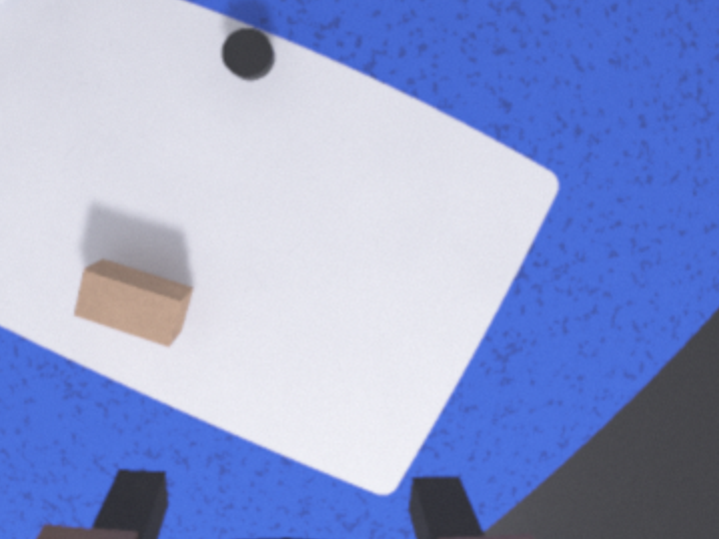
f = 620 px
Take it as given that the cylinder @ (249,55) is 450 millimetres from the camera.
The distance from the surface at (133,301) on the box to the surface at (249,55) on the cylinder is 209 millimetres.
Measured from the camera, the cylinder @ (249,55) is 450 millimetres away.
